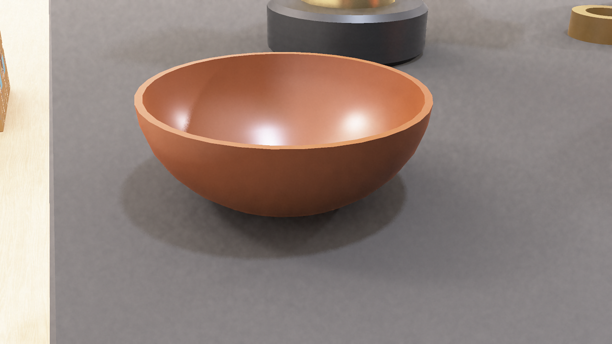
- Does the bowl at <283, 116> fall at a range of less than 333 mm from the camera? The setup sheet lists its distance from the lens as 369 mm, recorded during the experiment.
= No.
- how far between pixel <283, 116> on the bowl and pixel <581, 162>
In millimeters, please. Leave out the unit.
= 160
